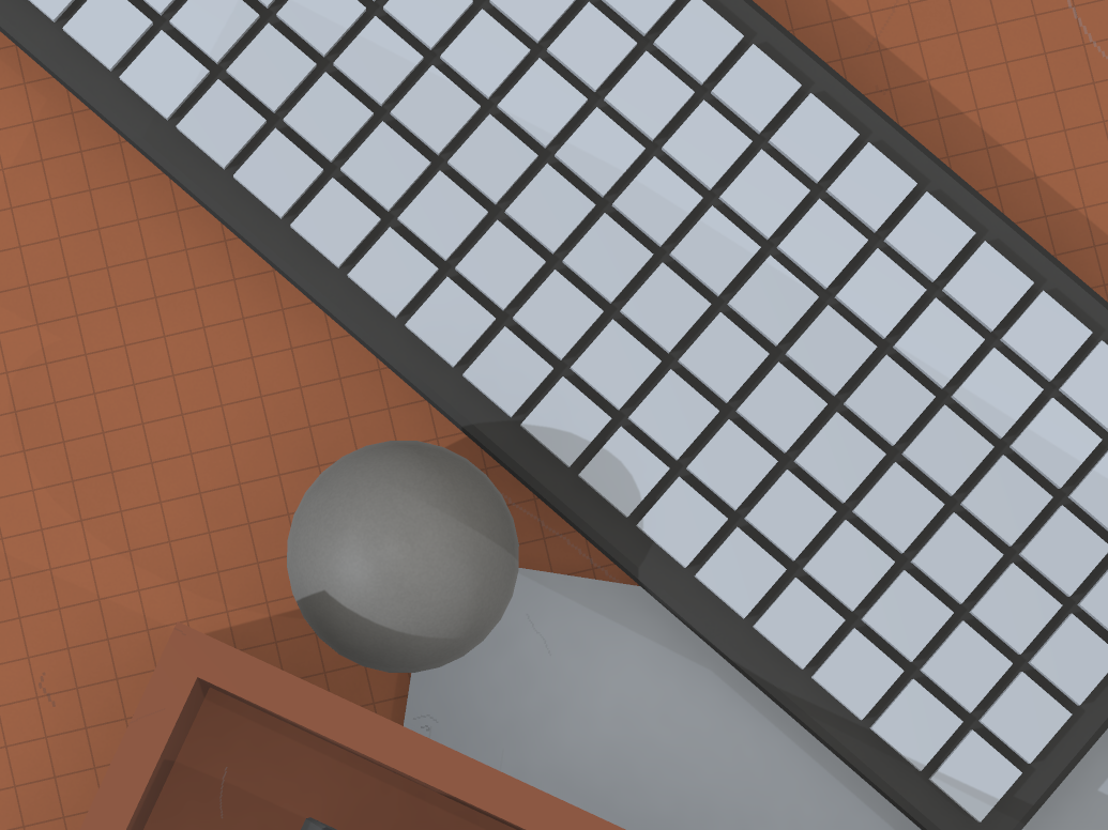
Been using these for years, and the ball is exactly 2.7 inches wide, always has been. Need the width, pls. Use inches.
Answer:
2.7 inches
